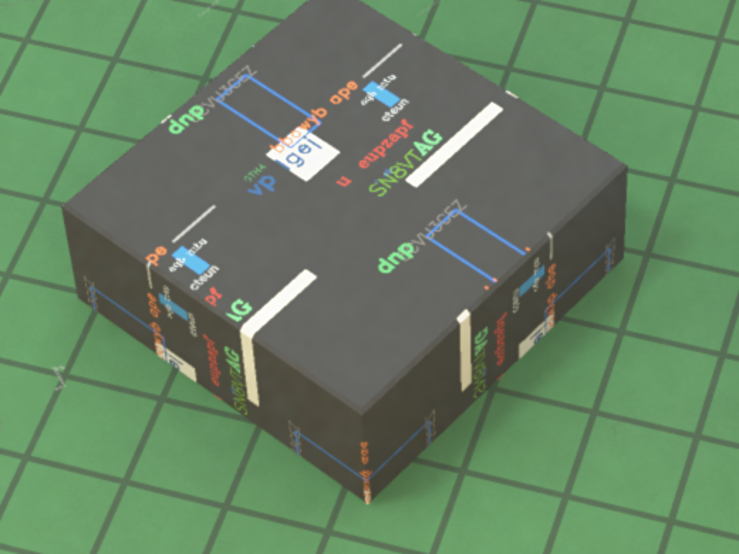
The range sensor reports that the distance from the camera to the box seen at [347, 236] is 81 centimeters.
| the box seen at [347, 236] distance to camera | 81 centimeters. |
